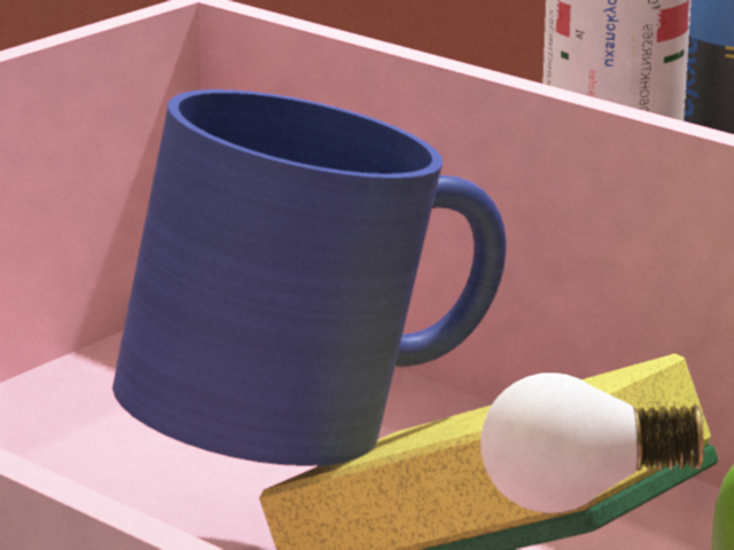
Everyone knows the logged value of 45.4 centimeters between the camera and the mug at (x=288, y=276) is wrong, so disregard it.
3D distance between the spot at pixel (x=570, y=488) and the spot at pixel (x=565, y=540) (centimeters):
15.2
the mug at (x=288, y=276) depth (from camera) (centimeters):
65.4
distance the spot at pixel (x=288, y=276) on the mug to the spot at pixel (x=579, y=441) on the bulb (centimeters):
10.5
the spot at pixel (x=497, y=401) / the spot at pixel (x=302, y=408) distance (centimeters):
8.1
